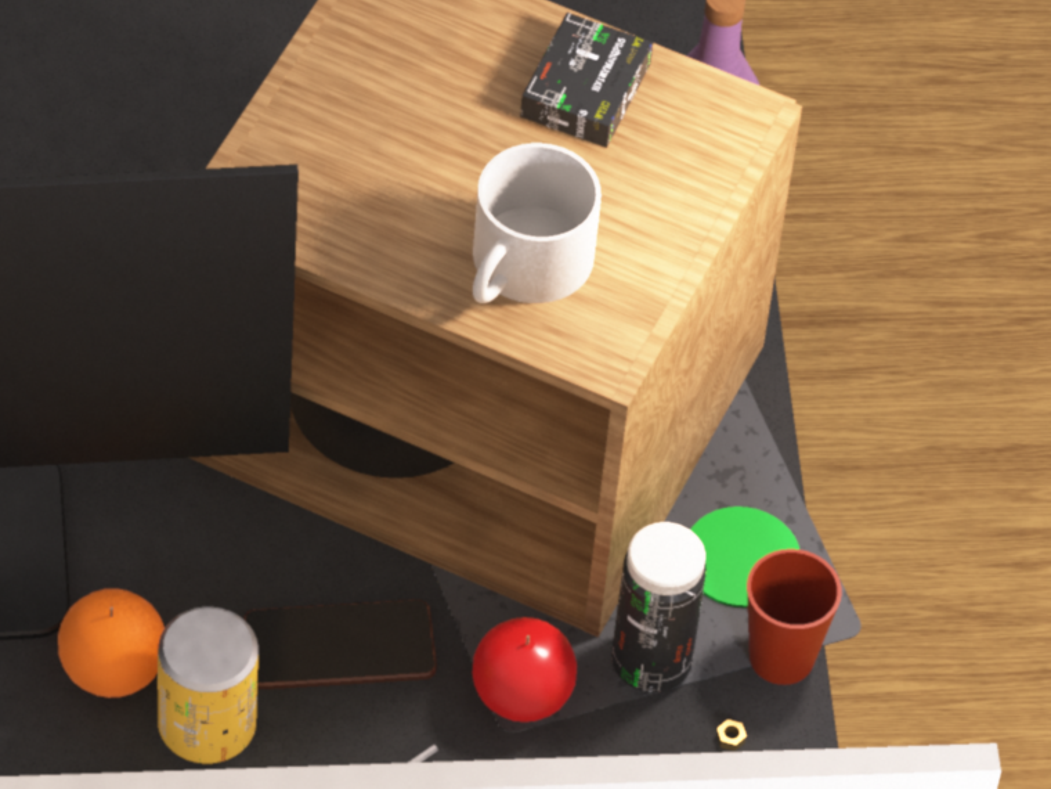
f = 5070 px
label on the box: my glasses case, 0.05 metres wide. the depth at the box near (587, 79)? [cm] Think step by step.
Physical span: about 7.4 cm
Endpoints: (543, 57), (629, 102)
Span in pixels = sqrt((629 - 543)^2 + (102 - 57)^2) = 97 px
Distance = focal length * physical span / span in pixels = 5070 * 7.4 / 97 = 386.8 cm
